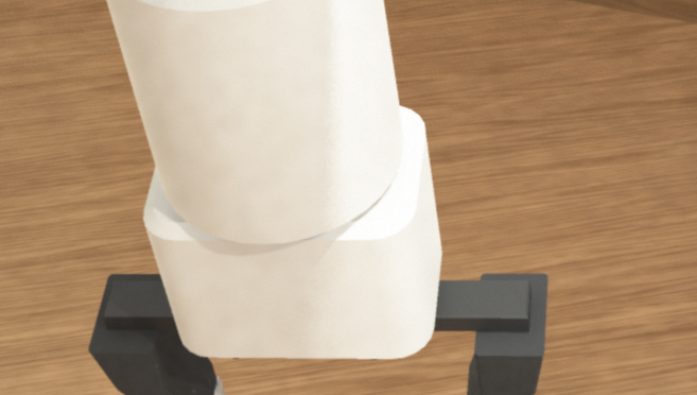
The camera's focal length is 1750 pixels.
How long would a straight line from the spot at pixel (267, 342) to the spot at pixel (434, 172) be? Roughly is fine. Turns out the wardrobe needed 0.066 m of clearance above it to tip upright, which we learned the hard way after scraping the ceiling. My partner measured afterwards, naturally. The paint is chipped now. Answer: 2.42 m
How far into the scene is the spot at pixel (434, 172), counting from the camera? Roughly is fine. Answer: 2.83 m
